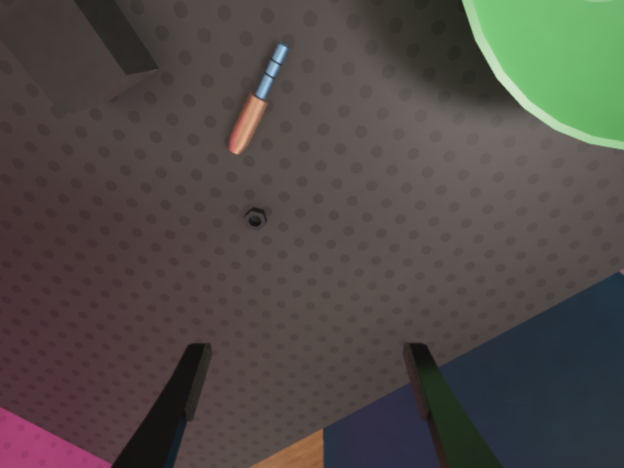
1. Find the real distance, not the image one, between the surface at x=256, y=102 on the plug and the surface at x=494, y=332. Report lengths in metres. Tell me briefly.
roughly 0.246 metres
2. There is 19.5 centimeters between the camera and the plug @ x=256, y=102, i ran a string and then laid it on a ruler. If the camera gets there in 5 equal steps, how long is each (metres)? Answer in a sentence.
Going by the figure you gave, it's 0.039 metres.
